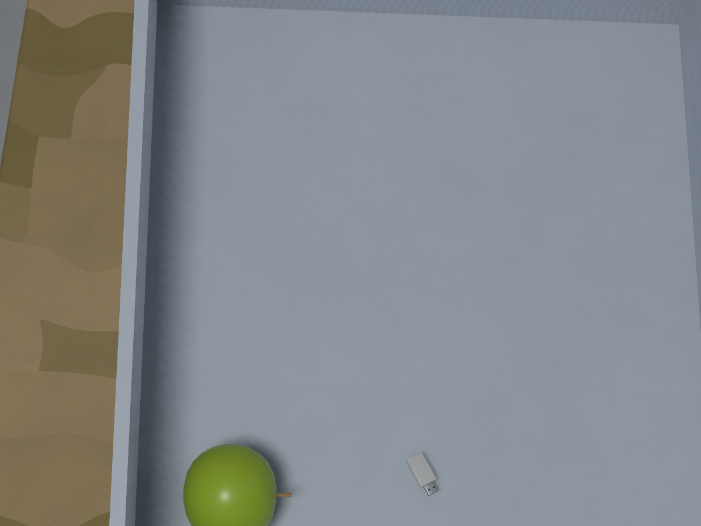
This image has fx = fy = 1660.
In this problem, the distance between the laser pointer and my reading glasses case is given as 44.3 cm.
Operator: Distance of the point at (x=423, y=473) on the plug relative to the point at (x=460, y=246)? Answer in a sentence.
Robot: A string stretched from the point at (x=423, y=473) on the plug to the point at (x=460, y=246) would measure 16.5 cm.
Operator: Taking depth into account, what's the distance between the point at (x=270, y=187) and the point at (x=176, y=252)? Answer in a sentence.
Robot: The straight-line distance between the point at (x=270, y=187) and the point at (x=176, y=252) is 8.1 cm.
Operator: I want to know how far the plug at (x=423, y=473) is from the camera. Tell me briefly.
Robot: The plug at (x=423, y=473) is at a depth of 108.7 cm.
